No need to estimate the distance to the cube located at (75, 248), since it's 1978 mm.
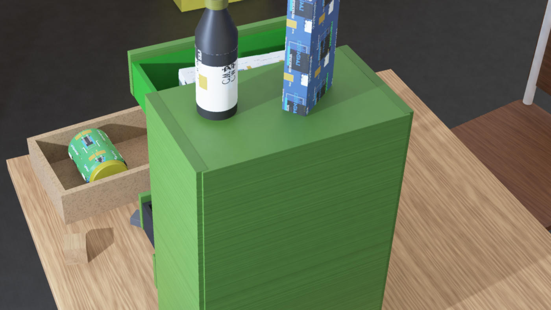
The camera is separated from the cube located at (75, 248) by 1978 mm.
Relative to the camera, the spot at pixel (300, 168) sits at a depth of 1446 mm.
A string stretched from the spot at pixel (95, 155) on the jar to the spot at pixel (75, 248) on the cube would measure 257 mm.
